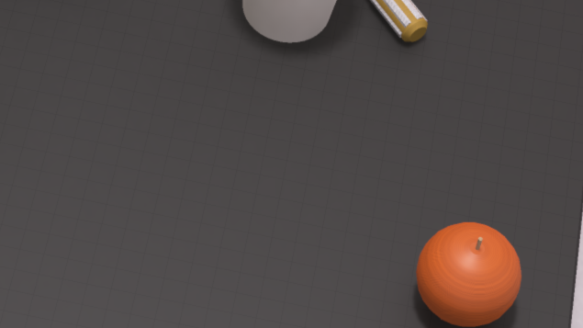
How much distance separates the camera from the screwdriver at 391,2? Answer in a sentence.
Its depth is about 1.61 m.
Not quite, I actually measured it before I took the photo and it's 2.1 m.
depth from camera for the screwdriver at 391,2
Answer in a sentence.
The camera is 2.1 m from the screwdriver at 391,2.
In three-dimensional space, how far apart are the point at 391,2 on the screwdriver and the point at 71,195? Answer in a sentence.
It comes to 0.33 m.
